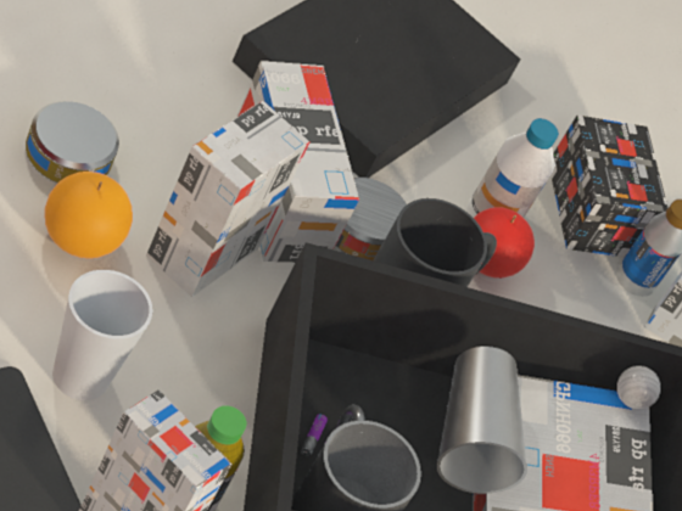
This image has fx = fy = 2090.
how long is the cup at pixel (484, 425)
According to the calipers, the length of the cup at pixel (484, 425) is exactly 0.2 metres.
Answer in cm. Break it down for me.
Physical size ≈ 20.0 cm (given)
So the length is 20.0 cm.
